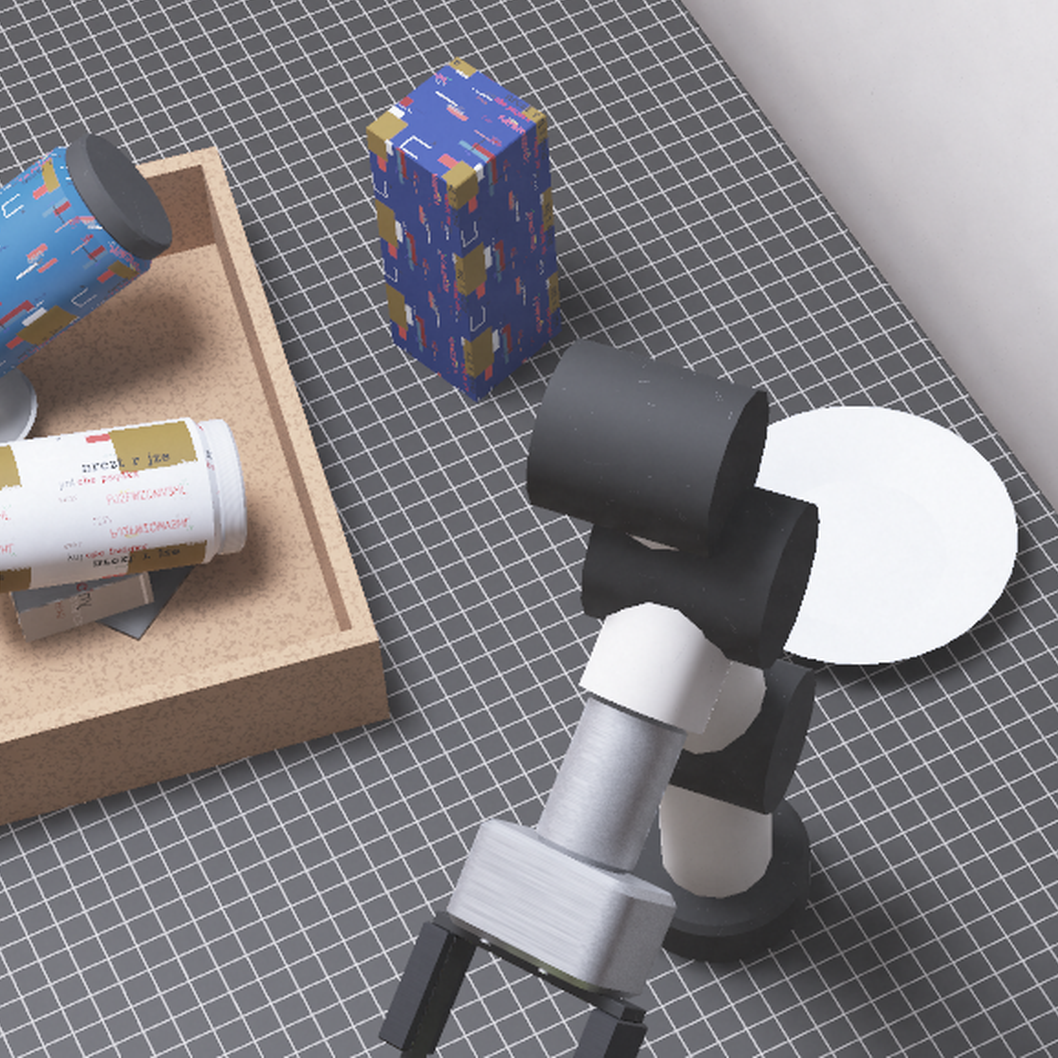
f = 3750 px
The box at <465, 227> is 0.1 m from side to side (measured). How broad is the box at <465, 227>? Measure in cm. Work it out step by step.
Real span = 10.0 cm (from the question)
Answer: 10.0 cm
